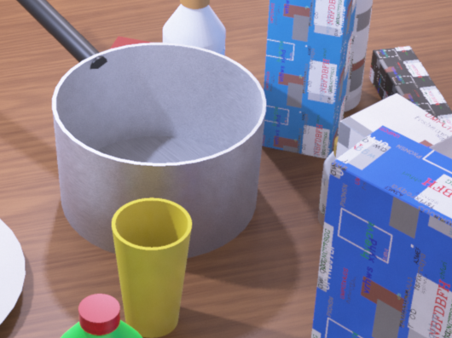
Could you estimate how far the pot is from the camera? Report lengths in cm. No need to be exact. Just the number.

133

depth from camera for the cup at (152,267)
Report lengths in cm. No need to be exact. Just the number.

105

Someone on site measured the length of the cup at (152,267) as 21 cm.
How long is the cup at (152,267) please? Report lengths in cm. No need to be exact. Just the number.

21

